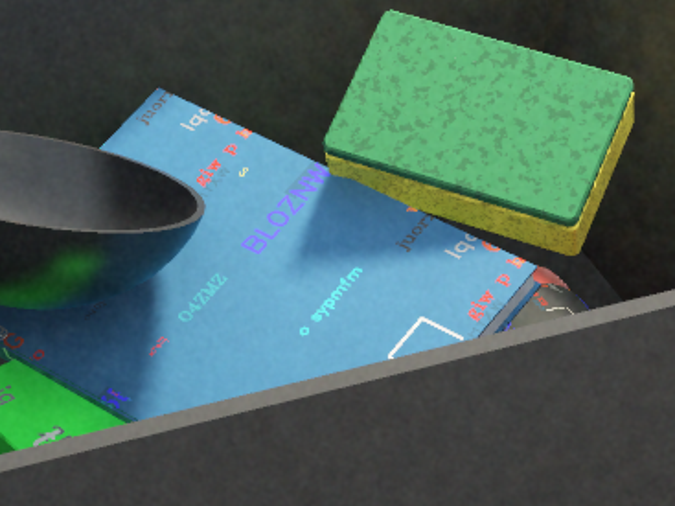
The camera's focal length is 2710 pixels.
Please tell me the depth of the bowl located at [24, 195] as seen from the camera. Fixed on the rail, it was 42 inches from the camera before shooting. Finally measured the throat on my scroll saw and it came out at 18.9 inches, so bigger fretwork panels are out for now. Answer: 42 inches.
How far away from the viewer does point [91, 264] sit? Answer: 37.9 inches.
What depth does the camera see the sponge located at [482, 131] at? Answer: 40.6 inches.
